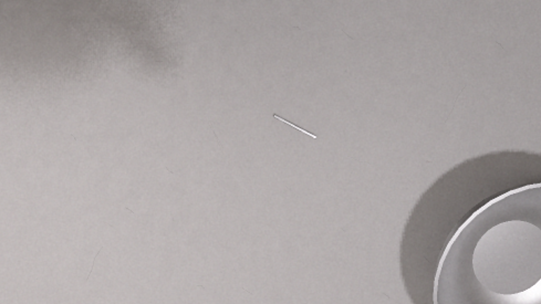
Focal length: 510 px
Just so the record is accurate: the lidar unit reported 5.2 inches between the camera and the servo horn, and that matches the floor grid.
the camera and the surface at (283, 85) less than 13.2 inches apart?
No

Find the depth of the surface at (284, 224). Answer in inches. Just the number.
17.8

